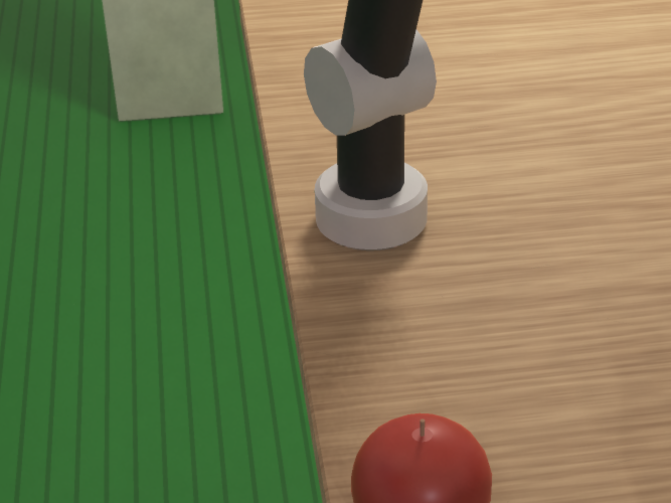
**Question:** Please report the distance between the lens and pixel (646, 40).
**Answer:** 1261 mm

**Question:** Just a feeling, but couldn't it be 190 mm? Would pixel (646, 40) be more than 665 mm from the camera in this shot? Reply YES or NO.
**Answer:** YES

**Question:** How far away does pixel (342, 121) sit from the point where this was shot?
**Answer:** 935 mm

